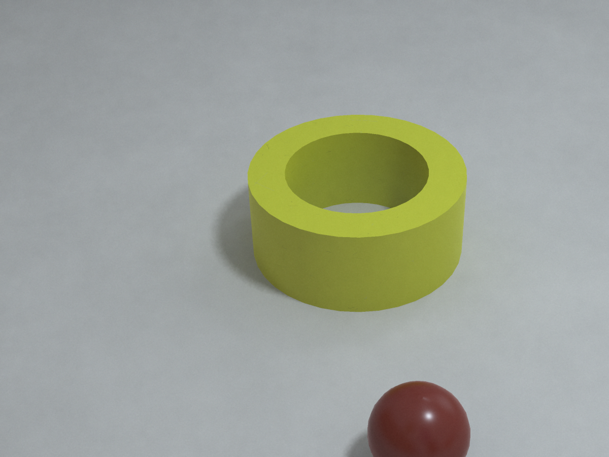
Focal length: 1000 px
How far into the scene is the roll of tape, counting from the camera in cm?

48.3 cm

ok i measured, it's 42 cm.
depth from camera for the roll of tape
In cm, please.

42 cm

